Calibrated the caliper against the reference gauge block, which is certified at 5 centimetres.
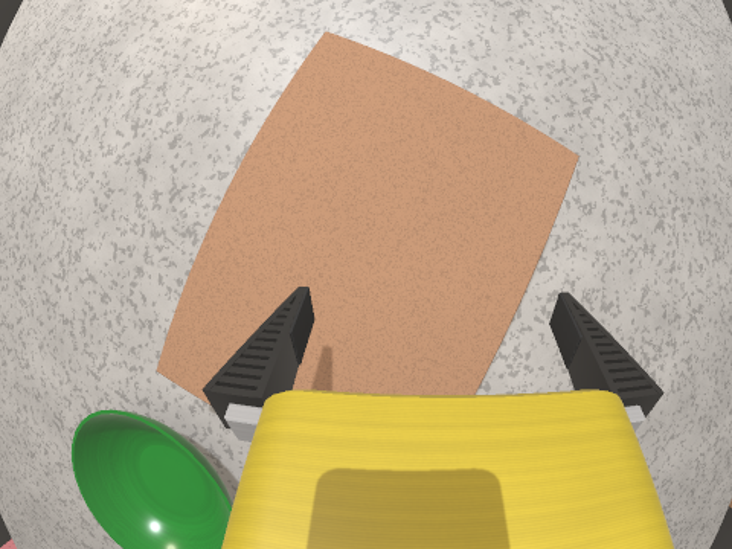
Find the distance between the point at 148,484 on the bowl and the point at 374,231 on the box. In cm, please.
The segment joining the point at 148,484 on the bowl and the point at 374,231 on the box has a length of 31.1 centimetres.
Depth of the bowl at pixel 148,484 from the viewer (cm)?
The z-distance from the camera to the bowl at pixel 148,484 is 25.9 centimetres.
